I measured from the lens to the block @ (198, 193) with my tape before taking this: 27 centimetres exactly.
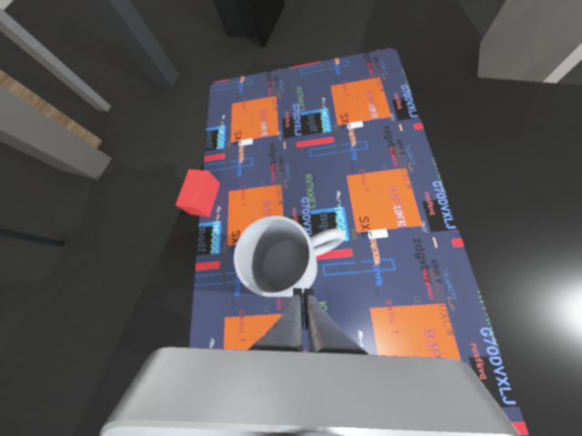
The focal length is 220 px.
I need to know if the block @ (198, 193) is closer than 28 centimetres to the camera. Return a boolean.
True
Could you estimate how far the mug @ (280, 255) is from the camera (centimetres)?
26
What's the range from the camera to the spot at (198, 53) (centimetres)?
170
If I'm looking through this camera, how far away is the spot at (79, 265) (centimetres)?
123
